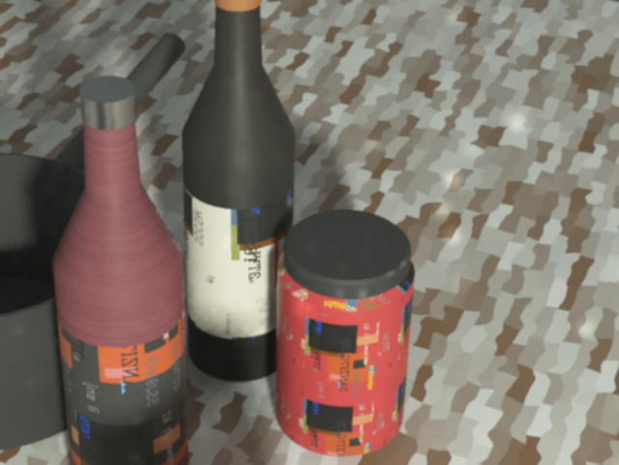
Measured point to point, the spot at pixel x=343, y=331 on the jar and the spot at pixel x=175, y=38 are 0.357 m apart.
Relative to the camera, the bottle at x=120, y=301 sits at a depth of 0.858 m.
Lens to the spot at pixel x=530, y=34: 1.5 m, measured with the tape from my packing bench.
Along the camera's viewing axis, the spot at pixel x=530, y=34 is 1.5 m out.
